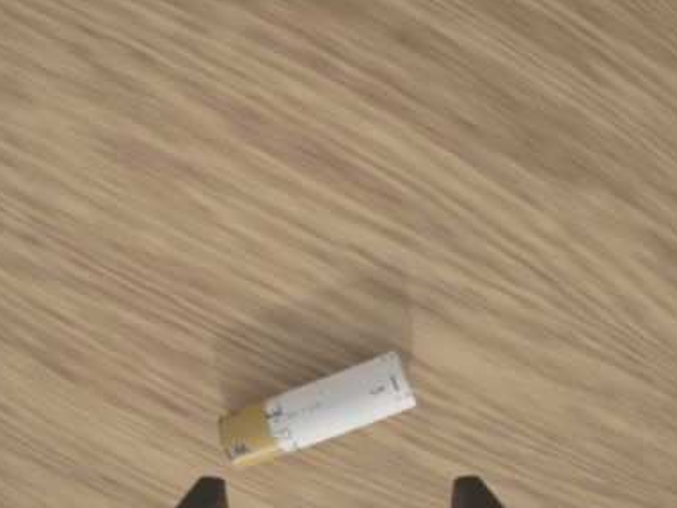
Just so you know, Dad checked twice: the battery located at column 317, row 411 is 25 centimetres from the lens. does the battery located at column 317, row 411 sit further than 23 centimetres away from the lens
Yes.
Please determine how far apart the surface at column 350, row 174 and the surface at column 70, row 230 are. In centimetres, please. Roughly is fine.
13 centimetres.
